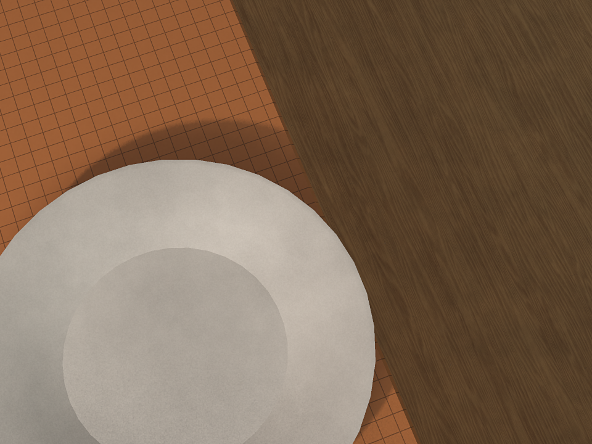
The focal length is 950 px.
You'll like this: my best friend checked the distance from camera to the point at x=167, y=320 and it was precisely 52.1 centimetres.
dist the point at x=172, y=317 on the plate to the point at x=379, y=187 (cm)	78
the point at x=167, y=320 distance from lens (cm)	52.1
